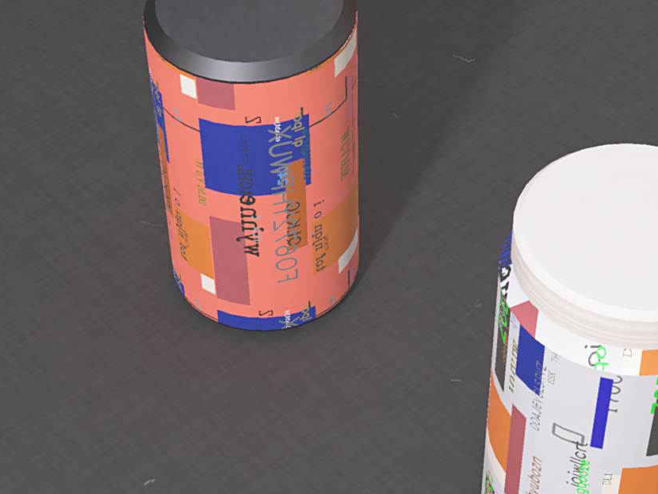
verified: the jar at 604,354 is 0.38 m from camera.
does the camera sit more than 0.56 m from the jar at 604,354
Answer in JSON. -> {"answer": false}
